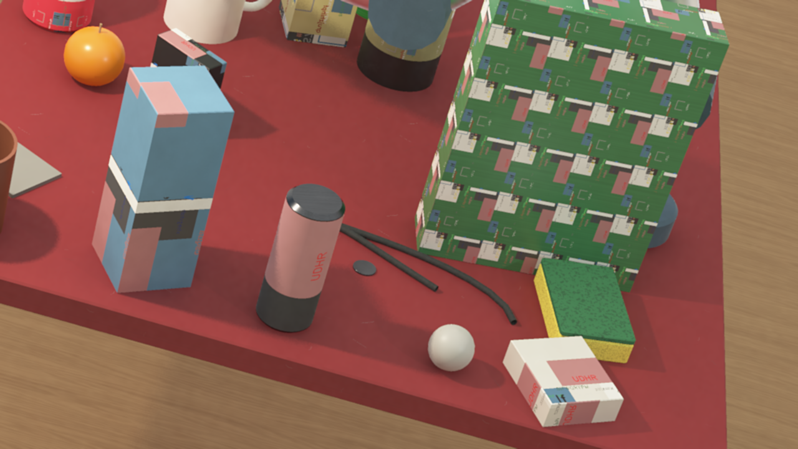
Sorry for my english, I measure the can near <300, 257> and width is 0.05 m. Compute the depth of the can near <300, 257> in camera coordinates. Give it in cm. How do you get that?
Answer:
True span ≈ 5.0 cm (your figure)
Edge pixels: (271, 250), (328, 266)
Apparent span = √((328 − 271)² + (266 − 250)²) = 59 px
Focal length ≈ 2060 px
Distance = focal length × true span ÷ apparent span = 2060 × 5.0 ÷ 59 = 174.6 cm
